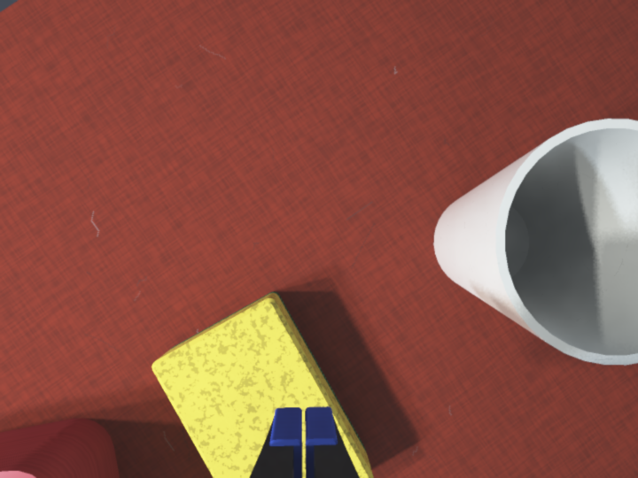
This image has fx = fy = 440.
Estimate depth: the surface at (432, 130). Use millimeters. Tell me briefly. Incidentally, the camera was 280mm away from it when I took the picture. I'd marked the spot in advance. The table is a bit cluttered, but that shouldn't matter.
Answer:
The depth is 280mm.
